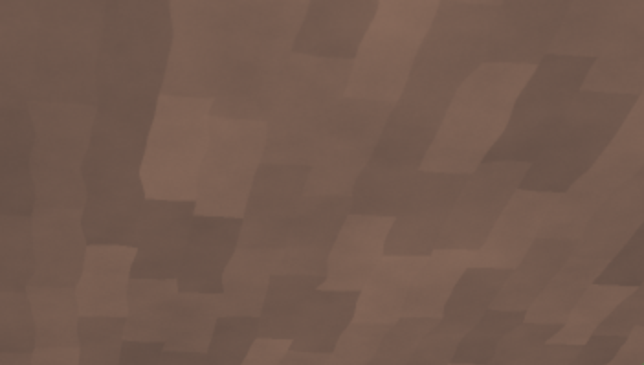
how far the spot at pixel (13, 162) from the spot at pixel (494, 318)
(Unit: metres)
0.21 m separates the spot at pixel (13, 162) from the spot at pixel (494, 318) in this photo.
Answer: 0.21 m.
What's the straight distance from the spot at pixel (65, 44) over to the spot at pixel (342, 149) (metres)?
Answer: 0.095 m.
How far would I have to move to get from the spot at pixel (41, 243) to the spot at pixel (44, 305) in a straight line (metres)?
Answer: 0.05 m.
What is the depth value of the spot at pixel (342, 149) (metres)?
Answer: 0.391 m.
